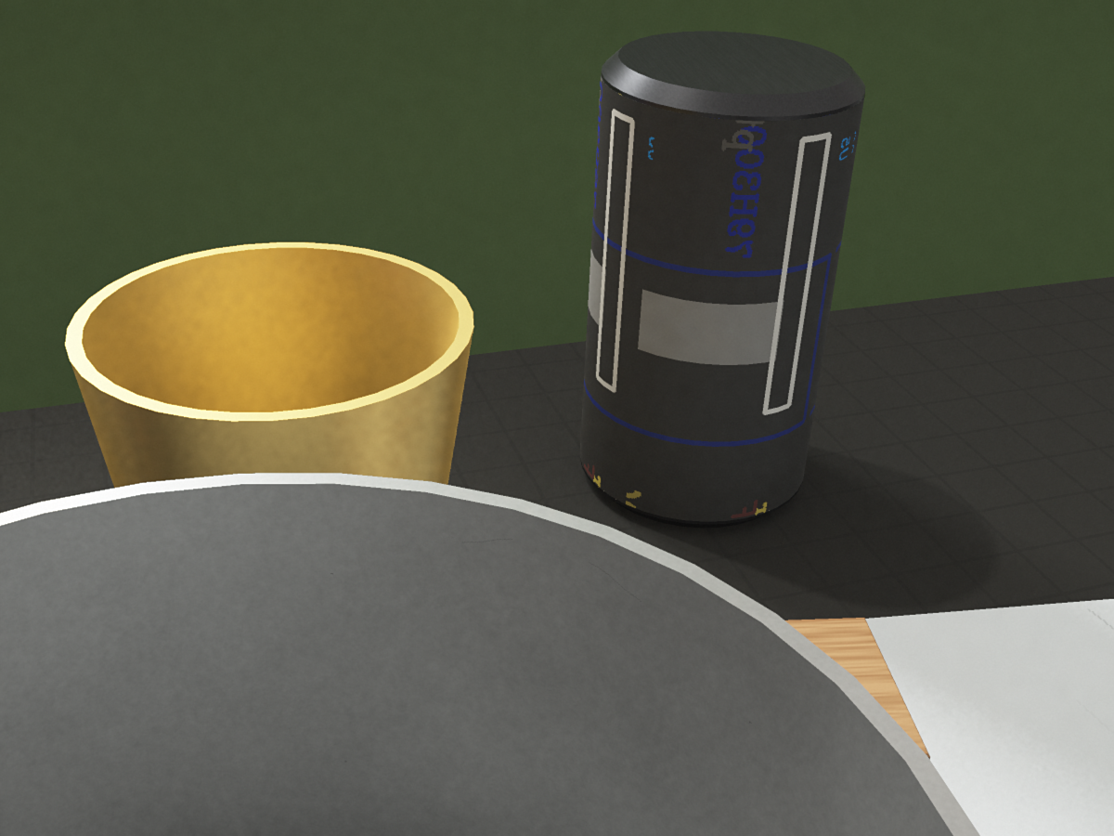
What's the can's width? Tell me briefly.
6.3 cm, roughly.

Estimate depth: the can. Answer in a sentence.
It's 31.6 cm away.

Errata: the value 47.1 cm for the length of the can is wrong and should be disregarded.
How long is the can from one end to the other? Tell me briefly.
Approximately 13.2 cm.

